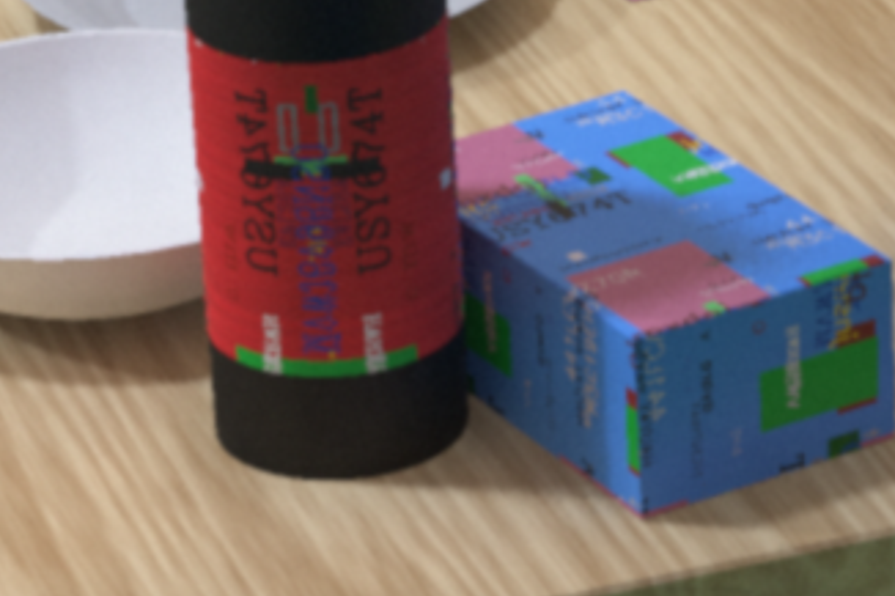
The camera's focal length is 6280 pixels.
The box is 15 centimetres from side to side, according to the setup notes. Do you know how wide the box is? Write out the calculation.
Actual size = 15.0 cm, as given
Answer: 15.0 cm
